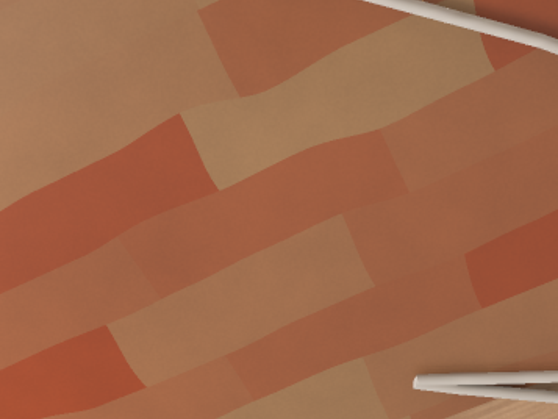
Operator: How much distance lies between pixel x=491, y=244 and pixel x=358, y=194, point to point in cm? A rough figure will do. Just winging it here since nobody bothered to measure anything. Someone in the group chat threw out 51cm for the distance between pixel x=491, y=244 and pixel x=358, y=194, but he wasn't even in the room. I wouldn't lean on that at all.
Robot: 4cm
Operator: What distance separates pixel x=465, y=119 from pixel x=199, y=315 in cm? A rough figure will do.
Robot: 9cm
